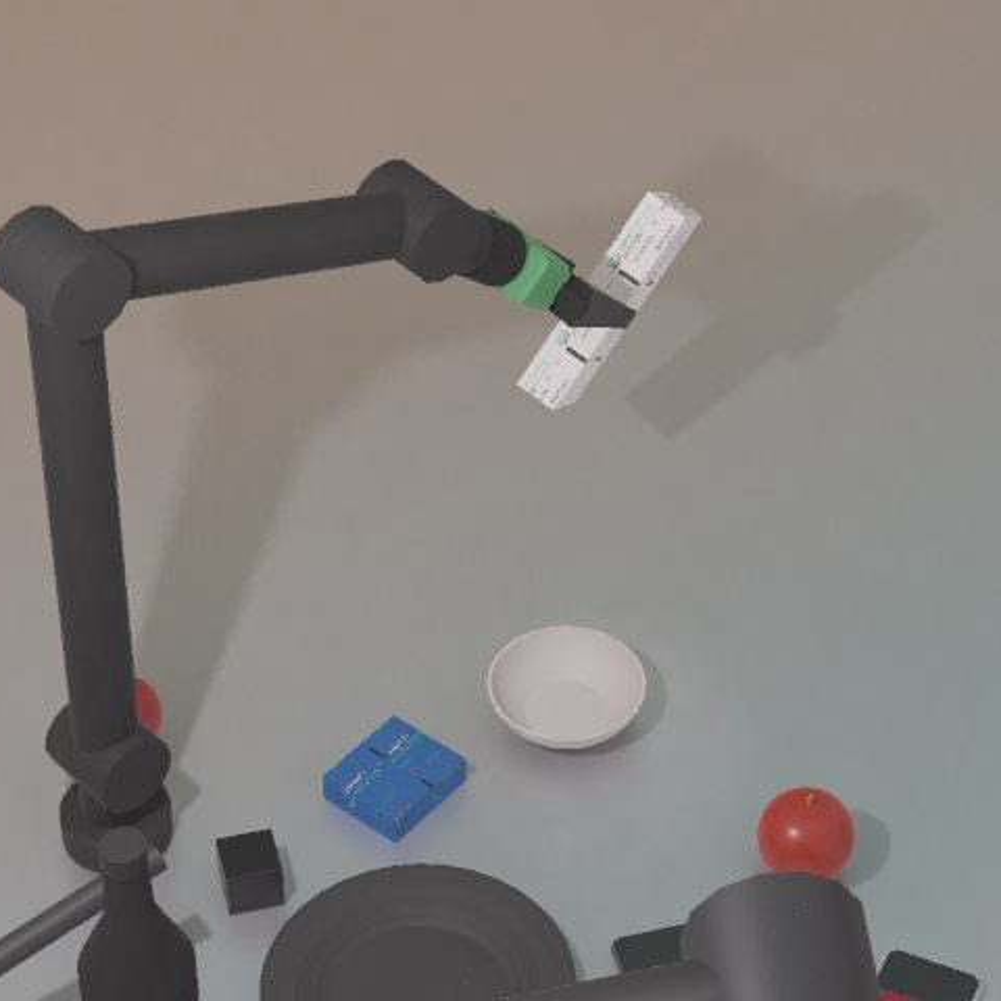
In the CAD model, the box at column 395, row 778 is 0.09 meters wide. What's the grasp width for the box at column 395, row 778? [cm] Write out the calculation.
True span = 9.0 cm (as stated)
So the width is 9.0 cm.
